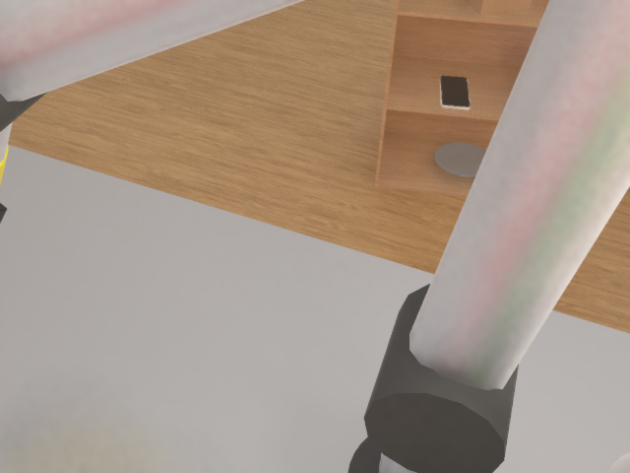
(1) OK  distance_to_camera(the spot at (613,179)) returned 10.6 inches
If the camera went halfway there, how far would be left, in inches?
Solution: That would be 5.3 inches.
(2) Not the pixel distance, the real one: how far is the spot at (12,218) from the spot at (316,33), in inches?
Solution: I get 75.6 inches.
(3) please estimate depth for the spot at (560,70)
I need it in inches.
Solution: 9.9 inches from the camera.
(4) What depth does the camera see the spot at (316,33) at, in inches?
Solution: Depth: 98.1 inches.
